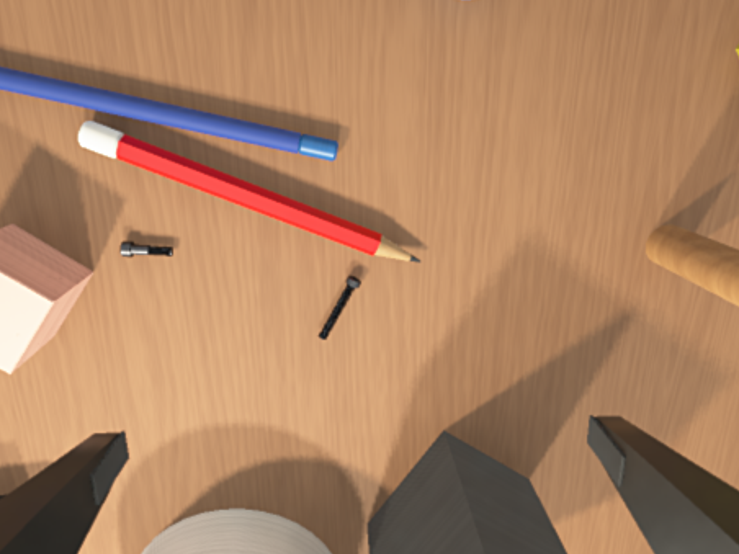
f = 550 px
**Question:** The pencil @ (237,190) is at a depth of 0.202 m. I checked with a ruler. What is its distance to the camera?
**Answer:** 0.202 m

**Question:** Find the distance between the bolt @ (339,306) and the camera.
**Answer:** 0.224 m

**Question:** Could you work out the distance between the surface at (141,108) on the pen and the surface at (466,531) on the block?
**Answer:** 0.19 m

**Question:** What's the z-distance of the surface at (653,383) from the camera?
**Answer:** 0.25 m

